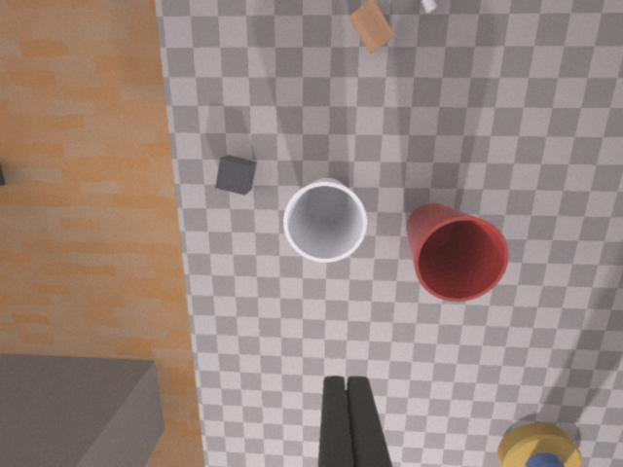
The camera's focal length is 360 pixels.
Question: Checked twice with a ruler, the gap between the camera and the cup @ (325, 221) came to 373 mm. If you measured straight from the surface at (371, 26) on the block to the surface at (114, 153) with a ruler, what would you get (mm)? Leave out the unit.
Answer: 1144

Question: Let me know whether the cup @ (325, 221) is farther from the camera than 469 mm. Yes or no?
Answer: No

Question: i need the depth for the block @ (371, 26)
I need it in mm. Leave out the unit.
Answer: 310

